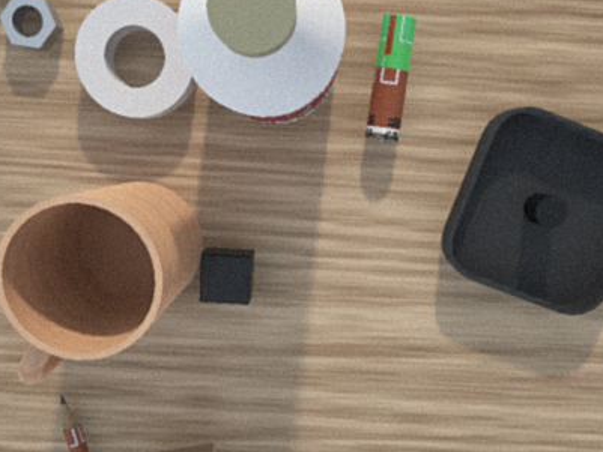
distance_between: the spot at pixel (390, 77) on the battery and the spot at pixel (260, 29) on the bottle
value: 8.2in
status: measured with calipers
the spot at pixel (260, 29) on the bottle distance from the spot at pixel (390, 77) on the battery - 8.2in.
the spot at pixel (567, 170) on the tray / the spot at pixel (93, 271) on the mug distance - 14.4in.
